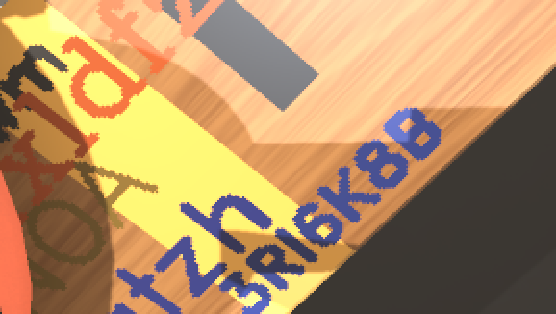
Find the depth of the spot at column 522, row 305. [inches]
44 inches
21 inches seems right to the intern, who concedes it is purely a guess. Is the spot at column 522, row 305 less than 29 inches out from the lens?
no
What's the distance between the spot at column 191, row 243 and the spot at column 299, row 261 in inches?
1 inch
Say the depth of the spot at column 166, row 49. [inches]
7 inches
